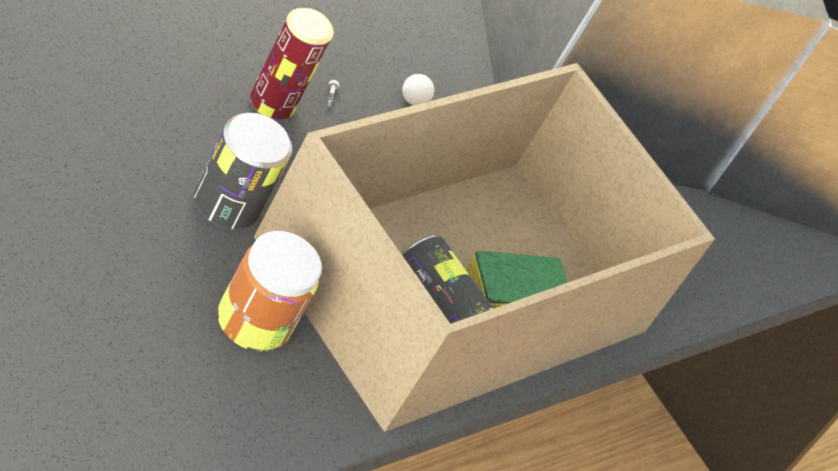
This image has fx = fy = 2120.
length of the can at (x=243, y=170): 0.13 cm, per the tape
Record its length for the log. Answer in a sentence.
0.13 cm can't be right. It looks like about 0.13 metres.
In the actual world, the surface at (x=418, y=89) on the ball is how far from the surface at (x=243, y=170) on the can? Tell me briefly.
Around 0.34 metres, point to point.
